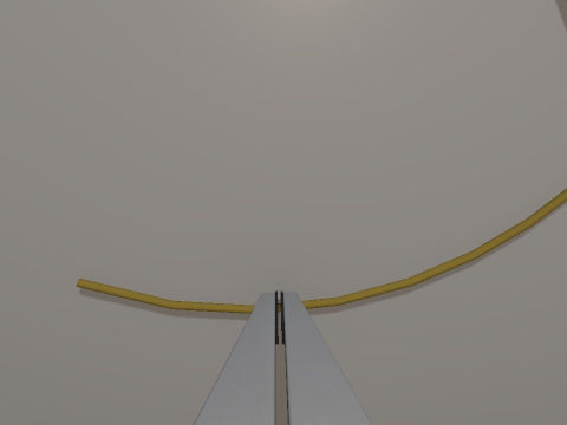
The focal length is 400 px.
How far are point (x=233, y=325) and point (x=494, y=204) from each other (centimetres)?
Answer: 10.8
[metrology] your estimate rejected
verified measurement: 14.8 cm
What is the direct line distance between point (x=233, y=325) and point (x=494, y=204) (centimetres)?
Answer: 14.8
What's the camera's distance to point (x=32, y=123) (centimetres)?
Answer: 18.2
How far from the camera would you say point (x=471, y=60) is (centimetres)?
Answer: 17.7
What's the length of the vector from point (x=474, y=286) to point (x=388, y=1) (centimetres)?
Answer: 14.6
